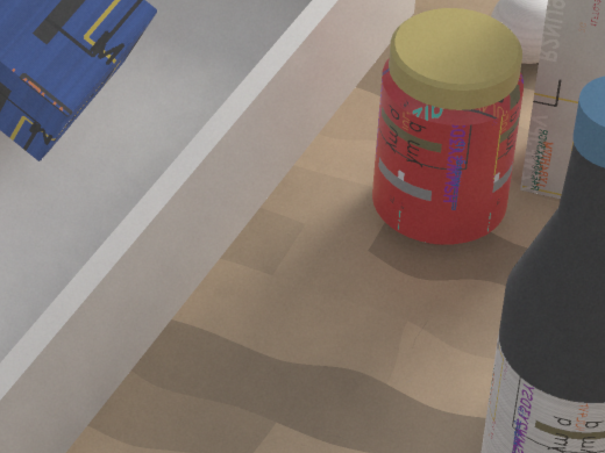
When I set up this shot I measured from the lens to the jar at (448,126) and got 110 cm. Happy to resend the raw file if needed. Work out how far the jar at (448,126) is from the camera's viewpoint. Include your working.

Depth = 110.0 cm (given)
Answer: 110.0 cm
